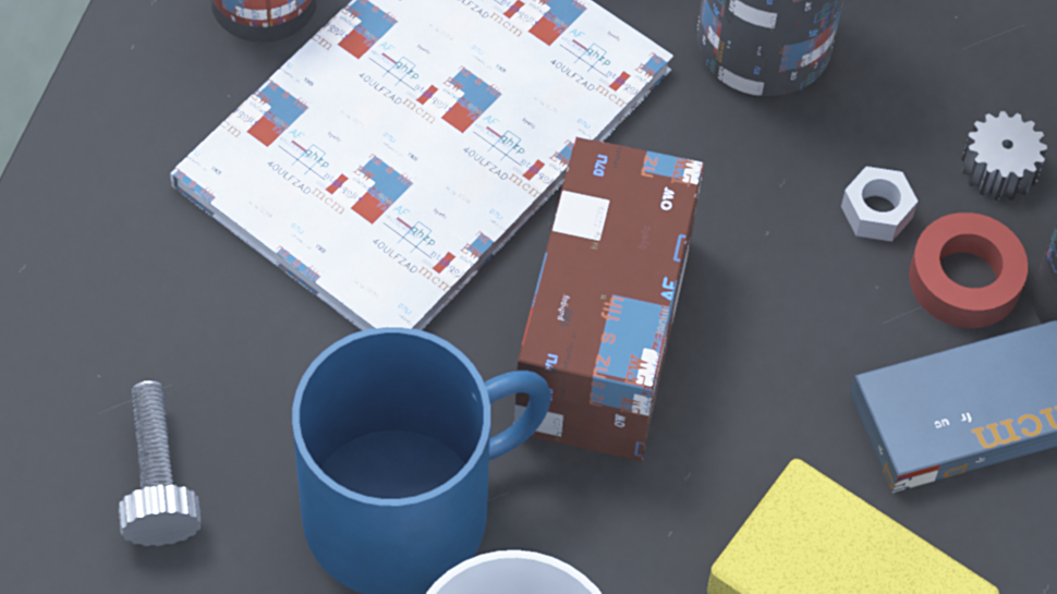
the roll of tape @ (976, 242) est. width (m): 0.06
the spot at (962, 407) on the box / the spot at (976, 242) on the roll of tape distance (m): 0.1
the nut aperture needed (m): 0.04
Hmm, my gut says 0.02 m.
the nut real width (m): 0.04
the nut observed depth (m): 1.39
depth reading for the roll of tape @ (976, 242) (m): 1.37
